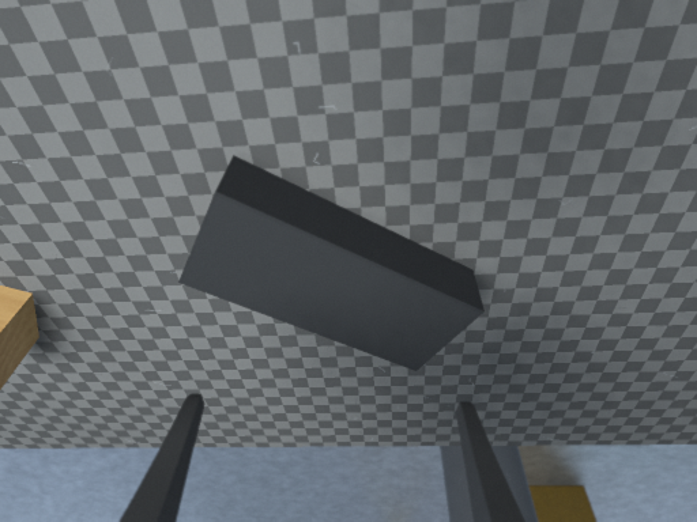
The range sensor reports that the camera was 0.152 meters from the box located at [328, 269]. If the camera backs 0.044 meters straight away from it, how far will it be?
Going by the figure you gave, it's 0.196 meters.
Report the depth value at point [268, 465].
Depth: 2.291 meters.
